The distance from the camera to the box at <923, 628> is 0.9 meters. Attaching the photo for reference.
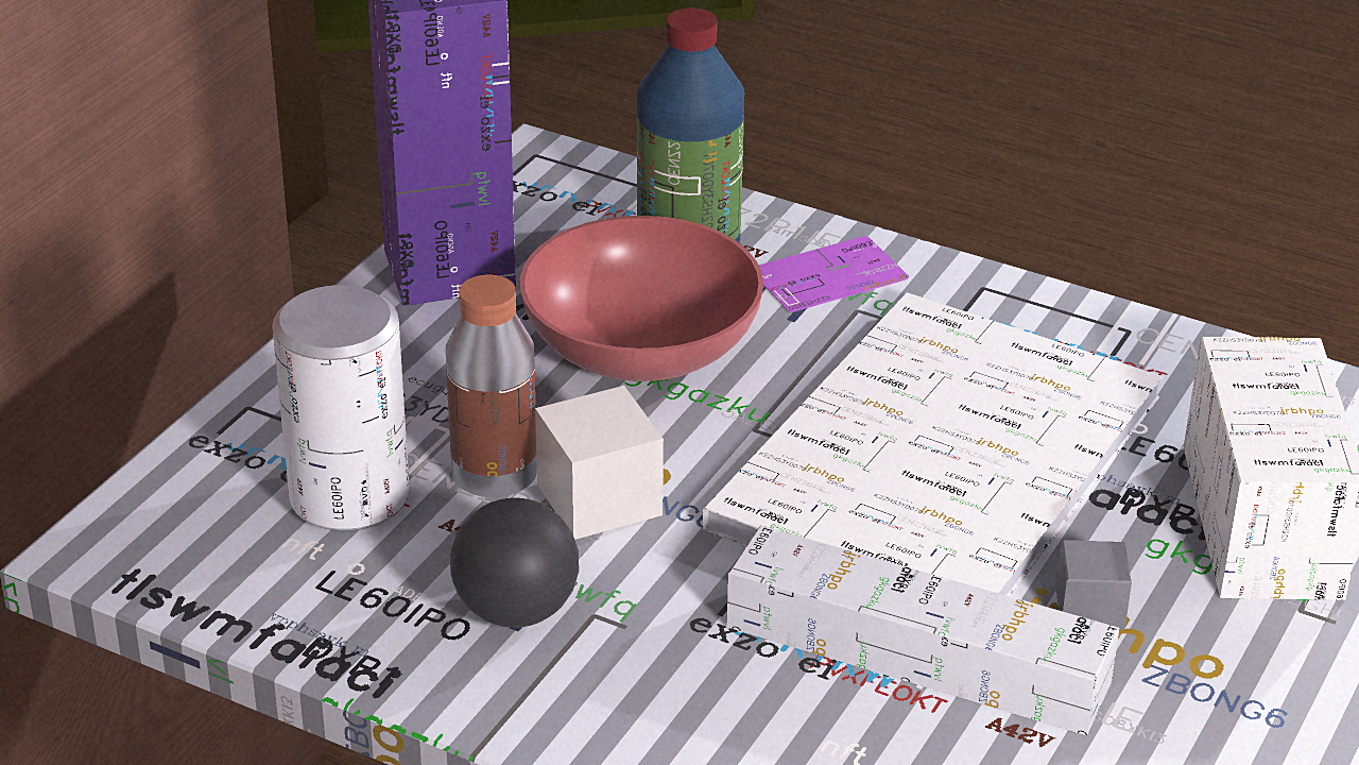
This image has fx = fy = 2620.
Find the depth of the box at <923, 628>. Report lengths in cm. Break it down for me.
Depth = 90.0 cm (as stated)
So the depth is 90.0 cm.
